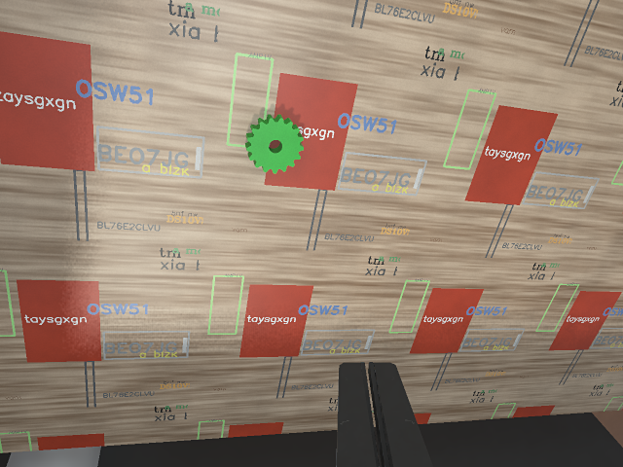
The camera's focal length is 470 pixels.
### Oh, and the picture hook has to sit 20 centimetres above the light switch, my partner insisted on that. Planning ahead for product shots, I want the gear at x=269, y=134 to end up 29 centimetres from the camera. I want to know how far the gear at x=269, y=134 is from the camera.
32 centimetres, roughly.

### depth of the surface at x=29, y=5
Somewhere near 26.3 centimetres.

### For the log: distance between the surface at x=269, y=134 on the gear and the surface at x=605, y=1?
Looks like 25.9 centimetres.

